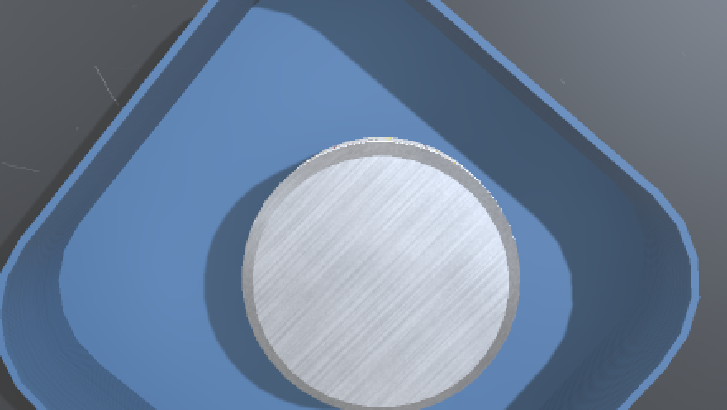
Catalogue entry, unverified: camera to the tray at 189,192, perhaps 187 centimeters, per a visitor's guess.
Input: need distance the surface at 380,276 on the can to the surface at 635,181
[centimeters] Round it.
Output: About 8 centimeters
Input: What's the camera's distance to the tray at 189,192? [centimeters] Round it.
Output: About 29 centimeters
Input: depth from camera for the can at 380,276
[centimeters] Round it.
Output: About 26 centimeters
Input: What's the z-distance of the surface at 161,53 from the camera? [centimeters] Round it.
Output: About 29 centimeters
